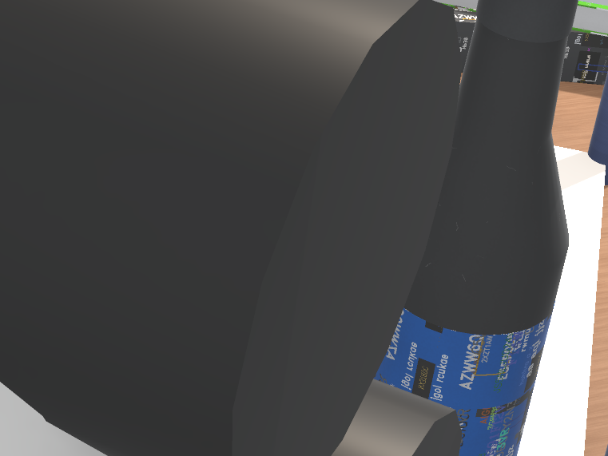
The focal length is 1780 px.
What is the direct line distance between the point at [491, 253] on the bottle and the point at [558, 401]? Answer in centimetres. 19.7 cm
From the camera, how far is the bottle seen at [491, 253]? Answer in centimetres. 56.5 cm
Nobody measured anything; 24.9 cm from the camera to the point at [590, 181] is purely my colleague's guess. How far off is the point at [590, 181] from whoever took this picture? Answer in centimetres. 90.2 cm
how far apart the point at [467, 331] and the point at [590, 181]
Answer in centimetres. 34.1 cm
